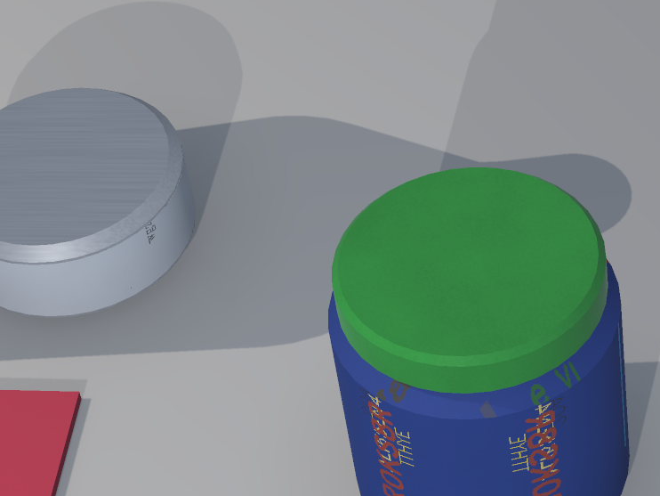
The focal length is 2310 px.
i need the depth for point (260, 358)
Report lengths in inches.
Estimated at 29.9 inches.

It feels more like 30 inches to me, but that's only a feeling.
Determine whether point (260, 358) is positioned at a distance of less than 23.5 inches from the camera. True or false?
false

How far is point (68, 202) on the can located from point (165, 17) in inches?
Around 5.5 inches.

